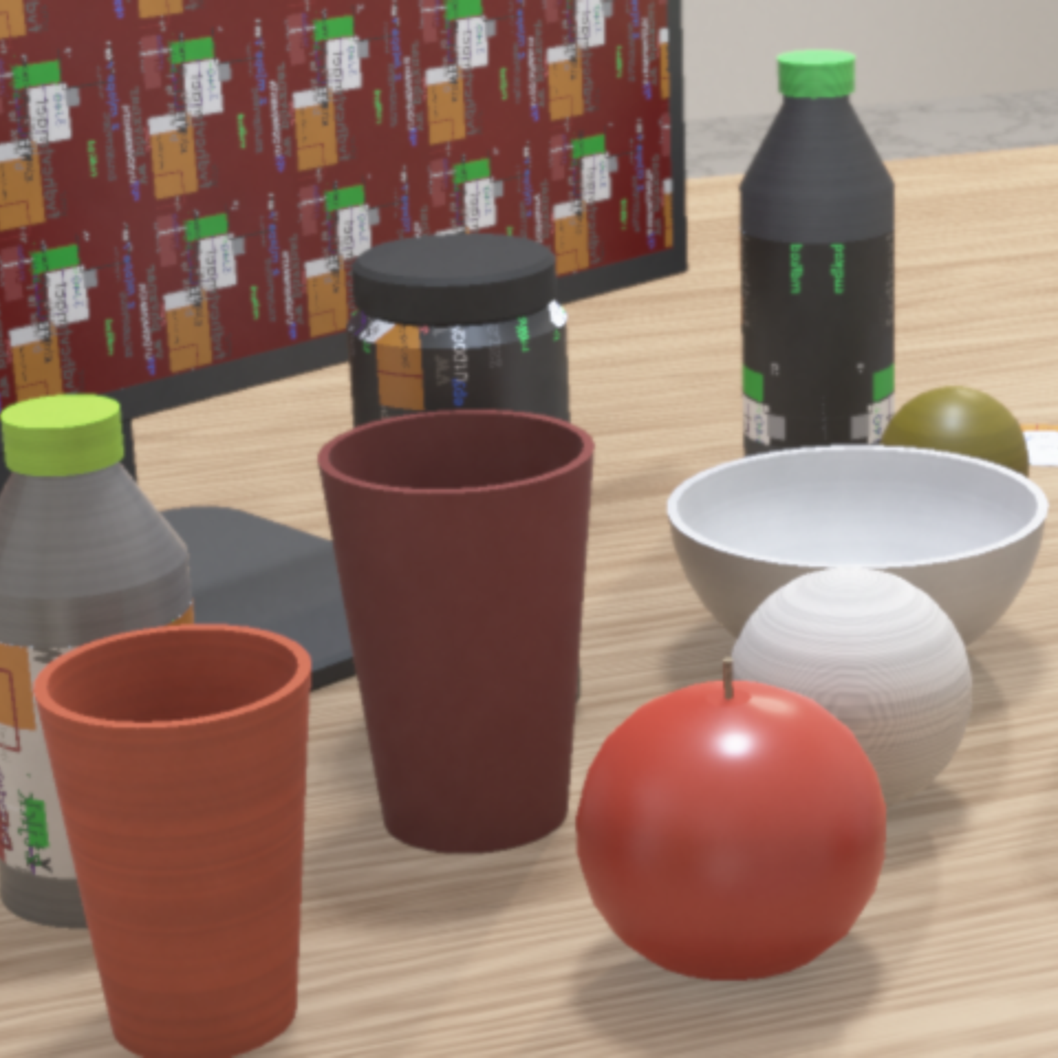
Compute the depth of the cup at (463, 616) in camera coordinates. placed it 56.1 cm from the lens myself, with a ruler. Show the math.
Distance ≈ 56.1 cm, as given
So the depth is 56.1 cm.
